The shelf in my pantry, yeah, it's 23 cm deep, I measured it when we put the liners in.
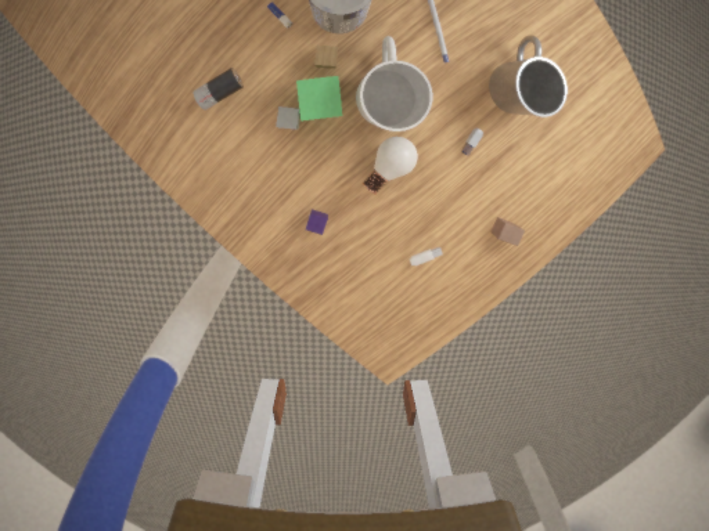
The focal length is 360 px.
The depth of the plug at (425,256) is 53 cm.
